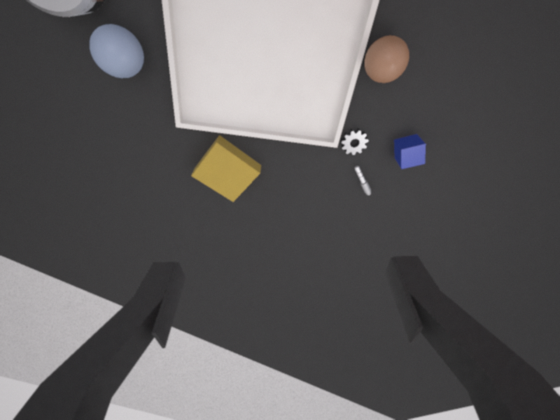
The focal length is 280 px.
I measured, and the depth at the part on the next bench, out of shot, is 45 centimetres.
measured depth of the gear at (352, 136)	35 centimetres
